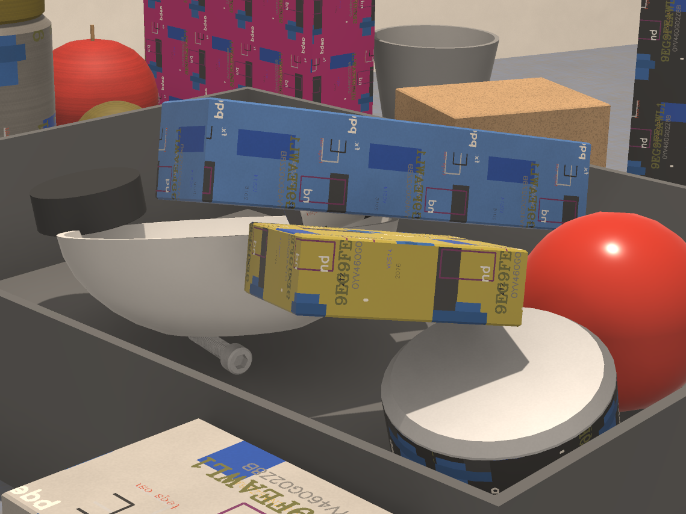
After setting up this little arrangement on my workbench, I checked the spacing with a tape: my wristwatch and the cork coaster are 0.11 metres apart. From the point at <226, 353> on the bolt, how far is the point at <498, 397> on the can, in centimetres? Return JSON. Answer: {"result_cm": 15.4}
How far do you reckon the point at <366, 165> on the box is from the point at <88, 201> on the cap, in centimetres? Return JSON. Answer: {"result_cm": 14.3}
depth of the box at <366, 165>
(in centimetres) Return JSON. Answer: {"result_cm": 57.9}
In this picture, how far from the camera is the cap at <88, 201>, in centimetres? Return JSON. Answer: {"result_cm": 65}
